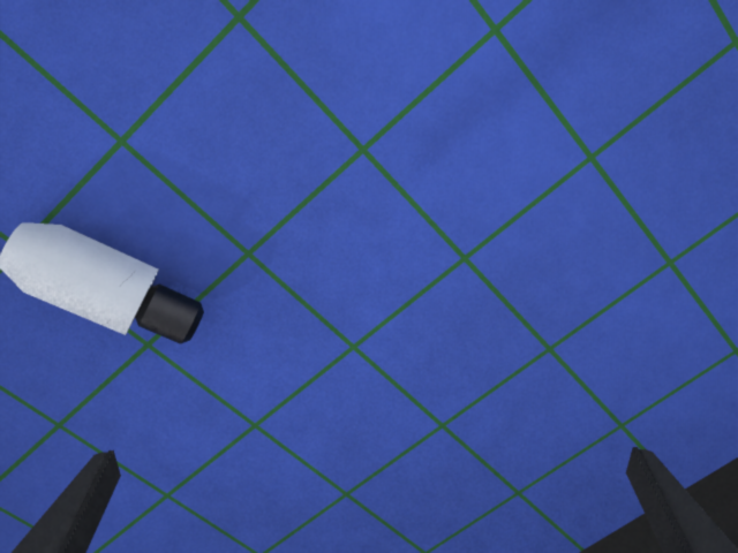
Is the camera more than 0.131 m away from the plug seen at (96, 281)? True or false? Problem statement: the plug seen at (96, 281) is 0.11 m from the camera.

false

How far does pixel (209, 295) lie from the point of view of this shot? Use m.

0.127 m

